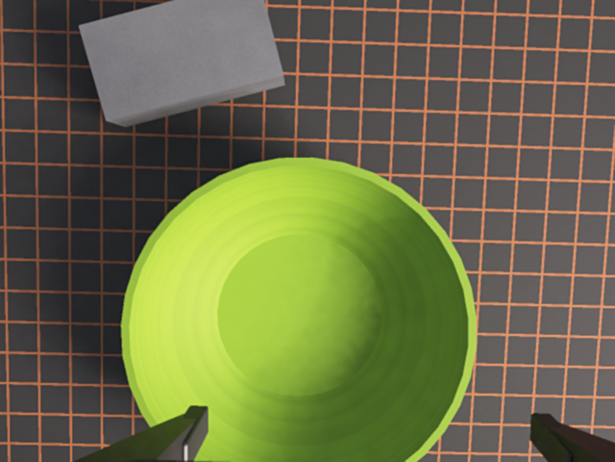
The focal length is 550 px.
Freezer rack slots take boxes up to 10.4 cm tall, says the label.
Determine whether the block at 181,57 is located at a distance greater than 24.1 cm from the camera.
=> No
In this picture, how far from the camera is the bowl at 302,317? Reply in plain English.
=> The bowl at 302,317 has a depth from the camera of 23.8 cm.
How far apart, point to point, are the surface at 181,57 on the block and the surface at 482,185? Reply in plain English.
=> The 3D distance between the surface at 181,57 on the block and the surface at 482,185 comes to 13.5 cm.
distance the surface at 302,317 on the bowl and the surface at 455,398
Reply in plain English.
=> Taking depth into account, the surface at 302,317 on the bowl and the surface at 455,398 are 7.1 cm apart.
